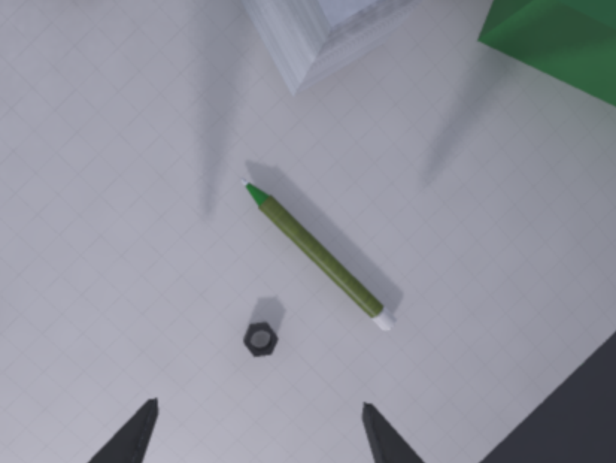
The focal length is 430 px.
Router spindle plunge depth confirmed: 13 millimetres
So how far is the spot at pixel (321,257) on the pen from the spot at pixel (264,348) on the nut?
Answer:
Approximately 56 millimetres.
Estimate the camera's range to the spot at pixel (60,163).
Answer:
Approximately 203 millimetres.
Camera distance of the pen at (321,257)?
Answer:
Approximately 221 millimetres.
